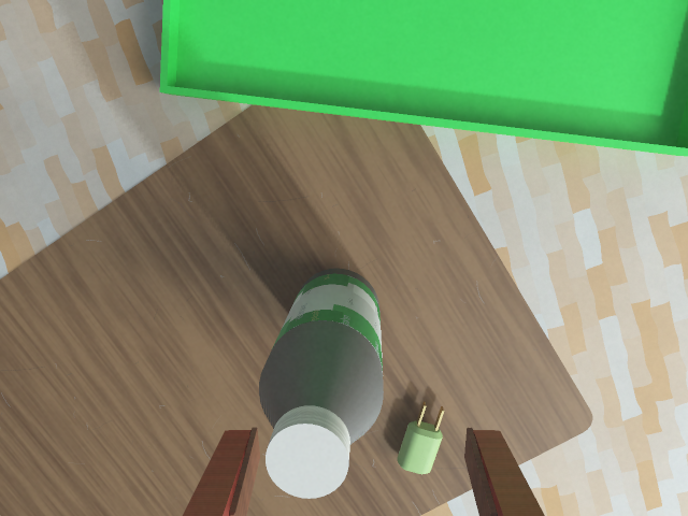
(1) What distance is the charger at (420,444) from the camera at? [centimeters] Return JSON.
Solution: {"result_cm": 36.3}
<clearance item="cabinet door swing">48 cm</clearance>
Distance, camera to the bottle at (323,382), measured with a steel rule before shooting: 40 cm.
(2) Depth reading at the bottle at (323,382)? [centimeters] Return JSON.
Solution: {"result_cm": 40}
